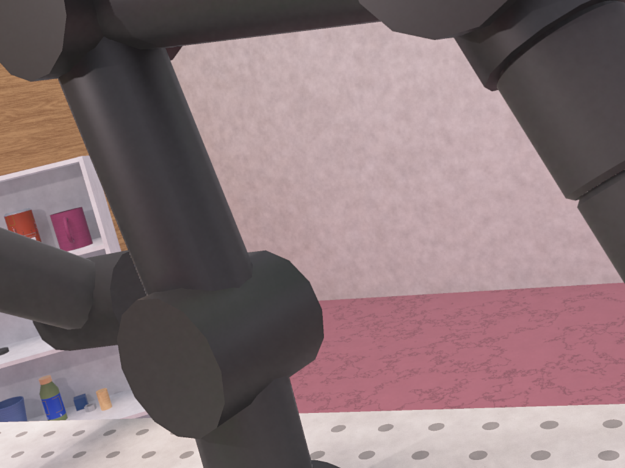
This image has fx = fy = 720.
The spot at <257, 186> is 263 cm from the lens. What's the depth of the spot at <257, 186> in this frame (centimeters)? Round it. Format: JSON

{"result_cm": 263}

